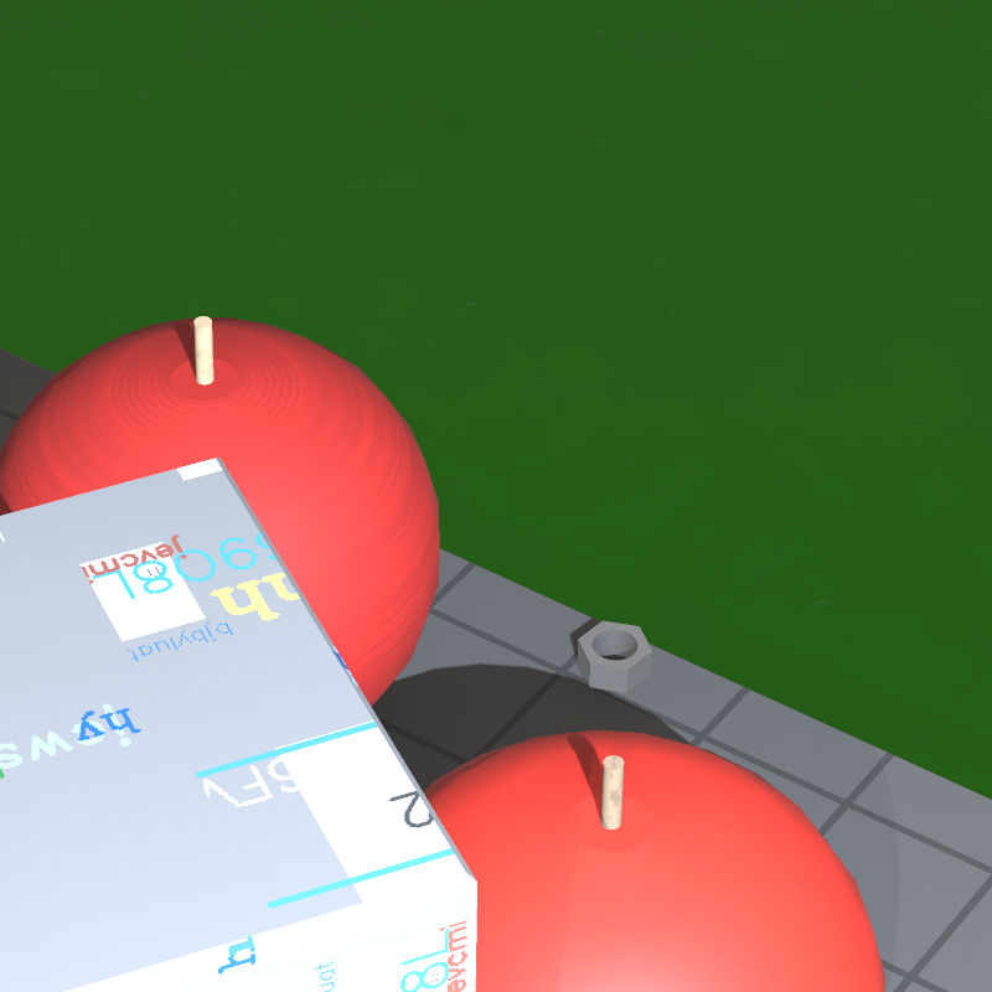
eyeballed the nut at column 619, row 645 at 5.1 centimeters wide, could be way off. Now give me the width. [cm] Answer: 1.1 centimeters
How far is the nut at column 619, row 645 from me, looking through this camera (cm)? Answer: 65.7 centimeters
